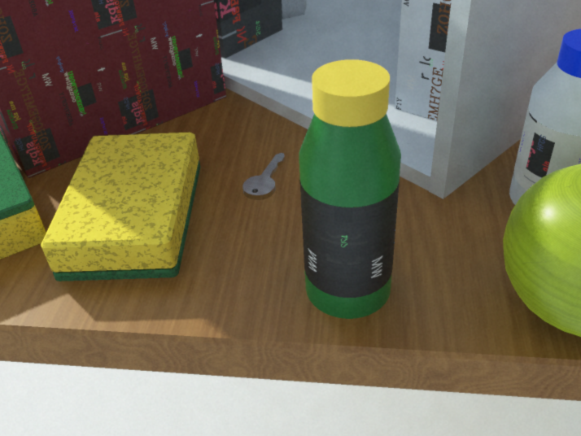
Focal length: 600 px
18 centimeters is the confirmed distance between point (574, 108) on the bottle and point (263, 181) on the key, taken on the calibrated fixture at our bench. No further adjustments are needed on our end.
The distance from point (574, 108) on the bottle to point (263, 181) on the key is 18 centimeters.
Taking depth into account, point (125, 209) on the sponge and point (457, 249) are 18 centimeters apart.
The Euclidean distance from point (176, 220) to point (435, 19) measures 20 centimeters.
